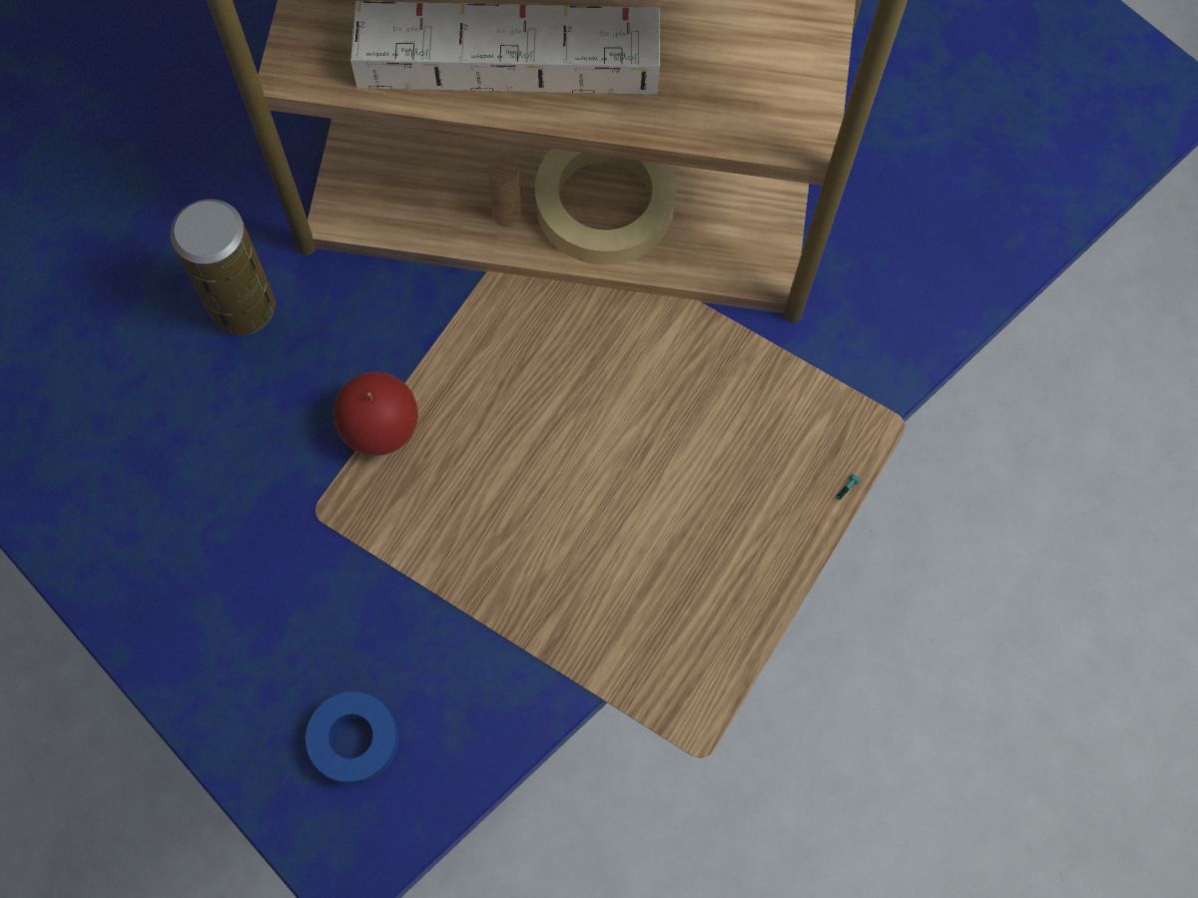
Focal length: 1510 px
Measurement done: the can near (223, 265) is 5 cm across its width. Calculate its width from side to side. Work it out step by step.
Real size ≈ 5.0 cm, as given
There's nothing to calculate: the width is 5.0 cm.
